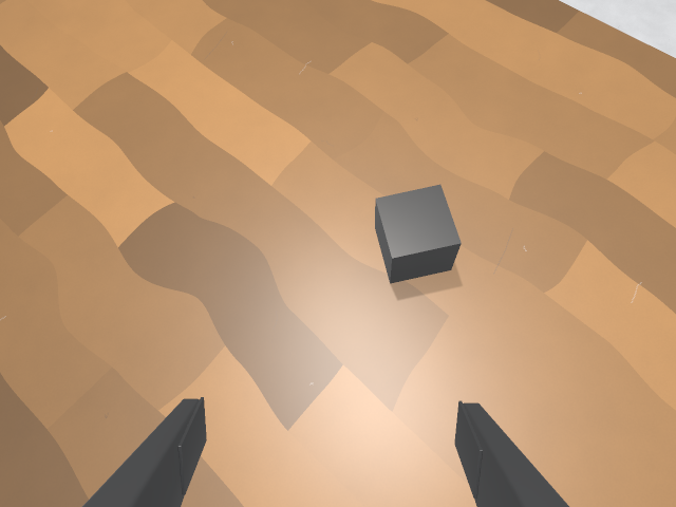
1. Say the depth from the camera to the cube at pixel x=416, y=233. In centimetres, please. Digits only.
22.3
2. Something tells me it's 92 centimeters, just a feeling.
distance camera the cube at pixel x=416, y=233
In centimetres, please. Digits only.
22.3
